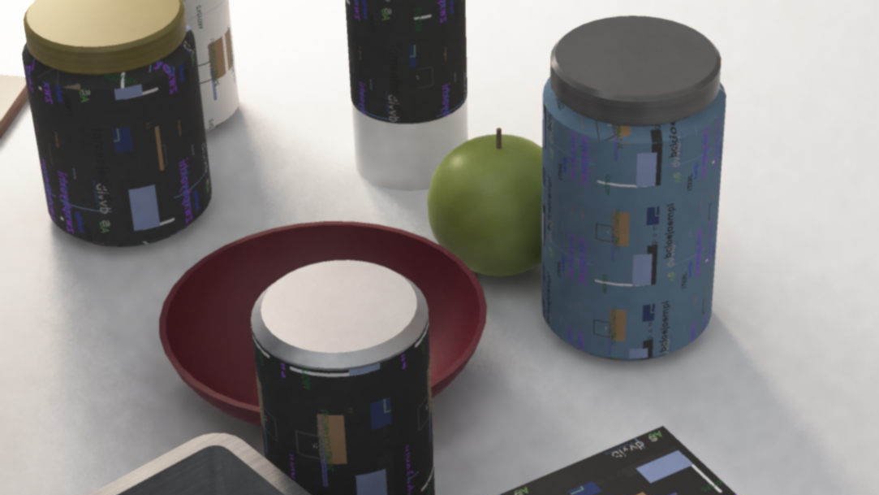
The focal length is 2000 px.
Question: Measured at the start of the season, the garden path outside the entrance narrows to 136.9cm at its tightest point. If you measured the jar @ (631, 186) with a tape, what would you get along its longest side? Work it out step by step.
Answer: Depth ≈ 89.4 cm
Endpoints: (632, 360), (634, 15)
Span in the image = √((634 − 632)² + (360 − 15)²) = 345 px
True span = depth × span in the image ÷ focal length = 89.4 × 345 ÷ 2000 = 15.4 cm
